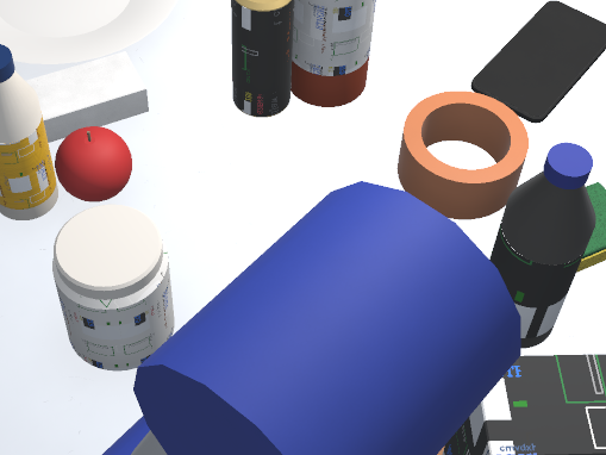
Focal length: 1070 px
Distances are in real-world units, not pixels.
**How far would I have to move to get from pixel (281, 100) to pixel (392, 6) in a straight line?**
7.5 in

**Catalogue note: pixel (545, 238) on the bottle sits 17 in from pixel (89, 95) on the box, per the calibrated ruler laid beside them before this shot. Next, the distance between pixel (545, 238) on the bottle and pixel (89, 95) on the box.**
17 in

